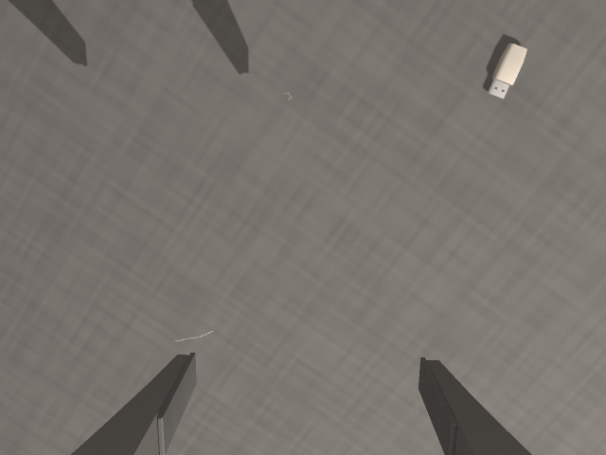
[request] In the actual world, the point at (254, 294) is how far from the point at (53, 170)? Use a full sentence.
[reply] The point at (254, 294) and the point at (53, 170) are 0.127 m apart.
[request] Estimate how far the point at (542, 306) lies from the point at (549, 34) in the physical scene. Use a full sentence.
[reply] The point at (549, 34) and the point at (542, 306) are 0.137 m apart.
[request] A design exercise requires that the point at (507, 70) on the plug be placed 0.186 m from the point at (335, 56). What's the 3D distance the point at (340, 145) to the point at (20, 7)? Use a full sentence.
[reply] The point at (340, 145) and the point at (20, 7) are 0.176 m apart.
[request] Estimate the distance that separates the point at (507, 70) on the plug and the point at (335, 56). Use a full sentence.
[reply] Between the point at (507, 70) on the plug and the point at (335, 56), the distance is 0.082 m.
